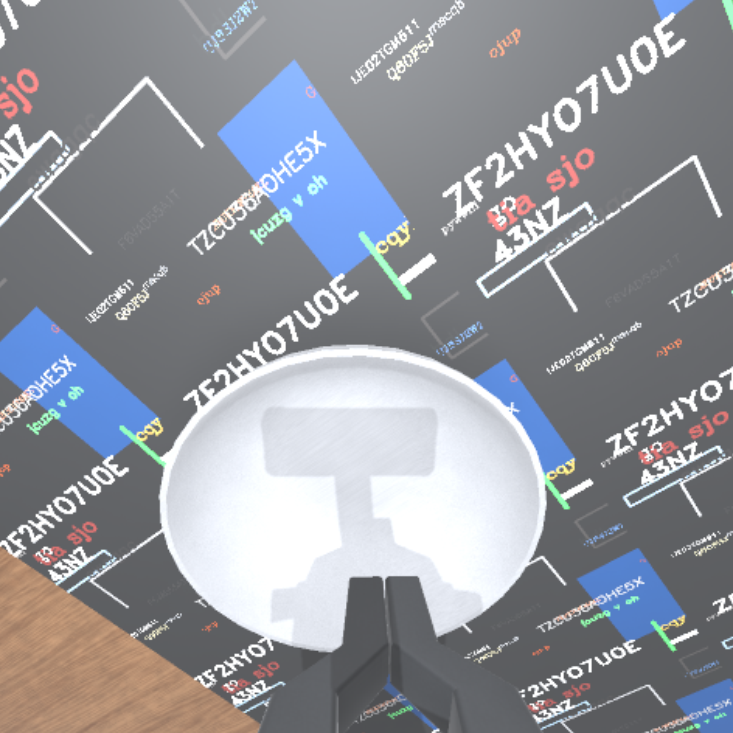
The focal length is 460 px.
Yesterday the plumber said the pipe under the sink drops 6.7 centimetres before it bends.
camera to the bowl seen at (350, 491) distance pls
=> About 26.9 centimetres.
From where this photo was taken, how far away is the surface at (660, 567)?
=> About 30.8 centimetres.
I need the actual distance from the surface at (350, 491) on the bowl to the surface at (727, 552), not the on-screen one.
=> About 24.9 centimetres.
